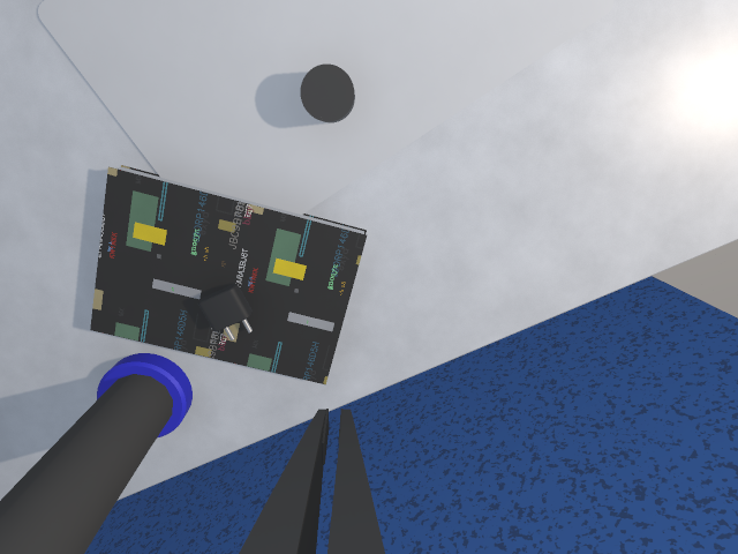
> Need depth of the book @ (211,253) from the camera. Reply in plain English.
The z-distance from the camera to the book @ (211,253) is 43.2 cm.
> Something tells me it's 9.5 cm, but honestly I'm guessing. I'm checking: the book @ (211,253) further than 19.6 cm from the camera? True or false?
True
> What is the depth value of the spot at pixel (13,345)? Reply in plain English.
Along the camera's viewing axis, the spot at pixel (13,345) is 48.2 cm out.
